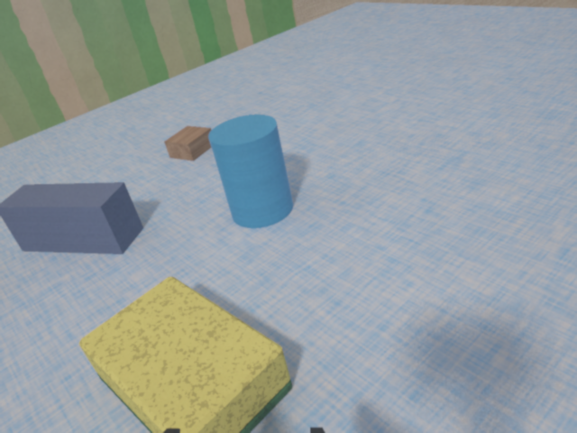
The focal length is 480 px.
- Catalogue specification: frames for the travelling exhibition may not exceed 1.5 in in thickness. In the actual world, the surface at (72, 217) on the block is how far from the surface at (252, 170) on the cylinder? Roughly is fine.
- 6 in
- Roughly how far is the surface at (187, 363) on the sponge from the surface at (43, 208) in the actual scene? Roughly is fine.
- 8 in
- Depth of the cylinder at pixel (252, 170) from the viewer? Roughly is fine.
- 13 in
